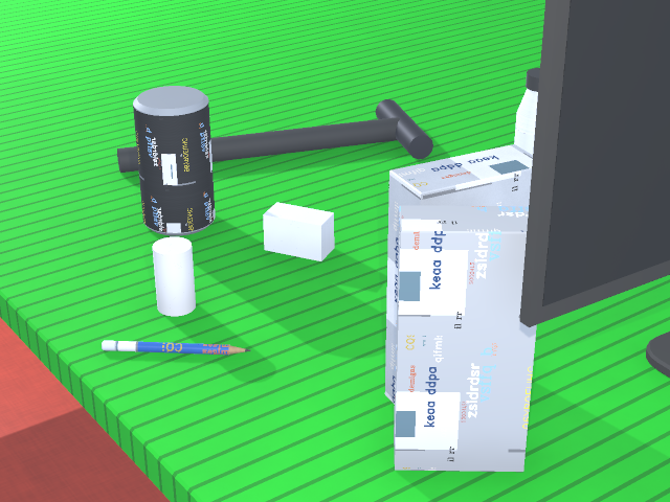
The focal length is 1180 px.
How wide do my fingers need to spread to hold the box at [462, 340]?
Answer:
approximately 84 mm
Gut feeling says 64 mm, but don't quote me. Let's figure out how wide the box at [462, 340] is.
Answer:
approximately 84 mm
